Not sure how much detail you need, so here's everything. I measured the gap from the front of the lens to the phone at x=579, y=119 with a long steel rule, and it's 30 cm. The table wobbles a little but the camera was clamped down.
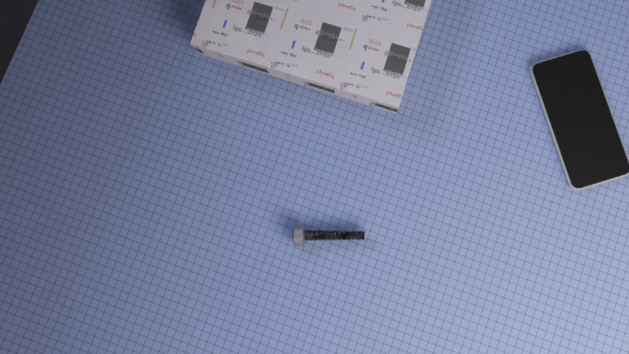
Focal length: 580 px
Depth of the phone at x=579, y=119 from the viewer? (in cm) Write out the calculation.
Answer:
Depth = 30.0 cm, as given
There's nothing to calculate: the depth is 30.0 cm.
